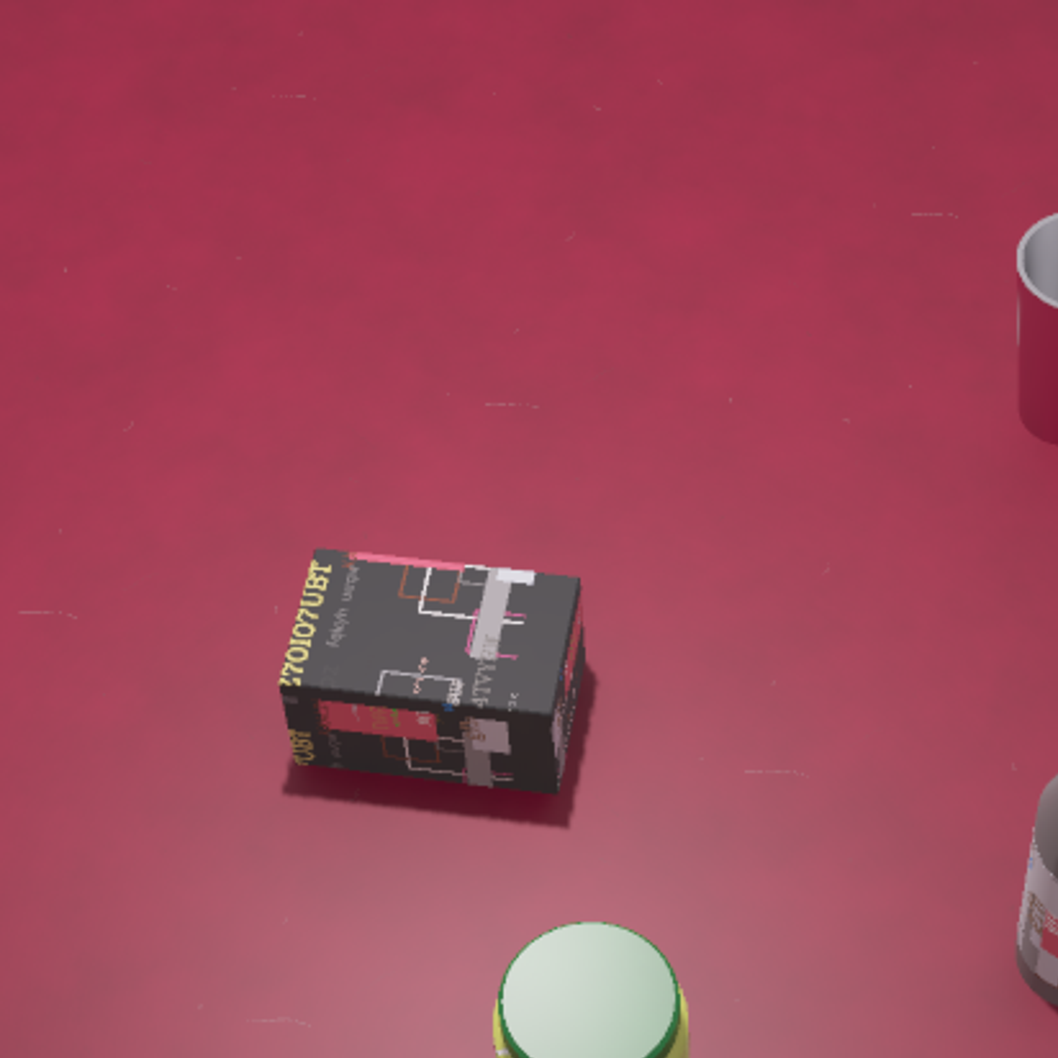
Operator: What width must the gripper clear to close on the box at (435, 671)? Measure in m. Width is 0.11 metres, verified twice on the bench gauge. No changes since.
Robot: 0.11 m
